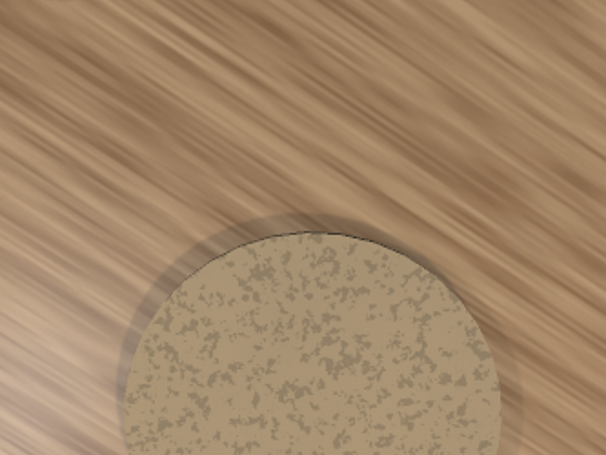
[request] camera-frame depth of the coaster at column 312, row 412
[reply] 20.2 cm
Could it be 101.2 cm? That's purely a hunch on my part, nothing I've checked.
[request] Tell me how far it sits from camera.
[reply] 20.2 cm
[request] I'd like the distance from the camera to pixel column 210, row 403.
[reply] 20.1 cm
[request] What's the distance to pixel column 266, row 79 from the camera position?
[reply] 19.6 cm
